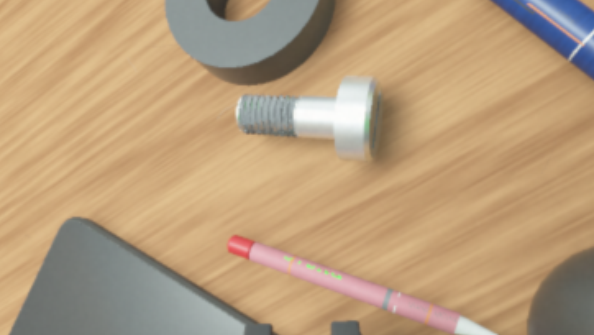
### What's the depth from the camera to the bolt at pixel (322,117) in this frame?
about 16.9 cm

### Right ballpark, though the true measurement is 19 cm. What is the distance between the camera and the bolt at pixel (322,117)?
19 cm

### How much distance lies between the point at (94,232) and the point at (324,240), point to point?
about 11.7 cm

